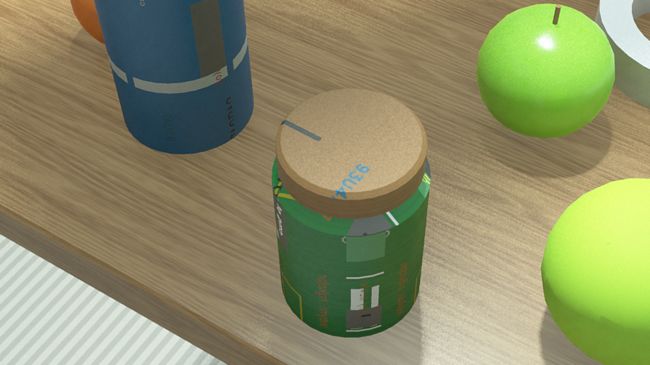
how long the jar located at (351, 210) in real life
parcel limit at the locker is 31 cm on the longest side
about 11 cm

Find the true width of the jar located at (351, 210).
about 6 cm

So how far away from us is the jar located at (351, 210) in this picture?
about 35 cm

